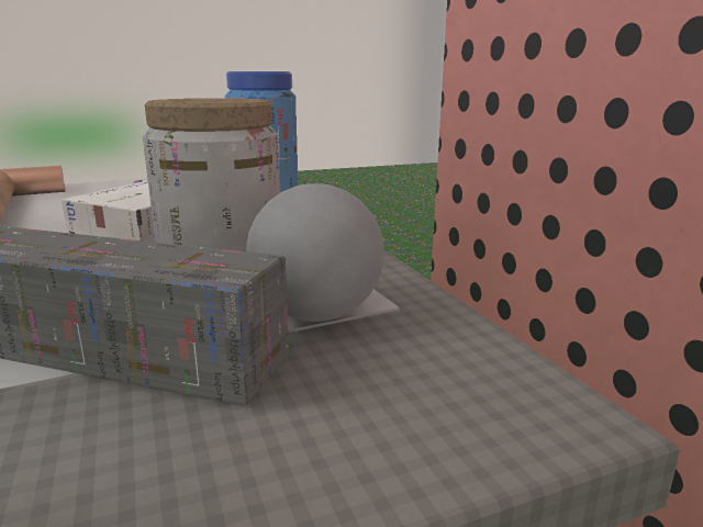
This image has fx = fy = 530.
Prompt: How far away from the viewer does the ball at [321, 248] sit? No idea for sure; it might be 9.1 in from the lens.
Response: The camera is 9 in from the ball at [321, 248].

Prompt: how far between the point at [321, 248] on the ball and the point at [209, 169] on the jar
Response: I'd say 4.2 in.

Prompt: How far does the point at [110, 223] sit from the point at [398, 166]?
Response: Roughly 200.3 in.

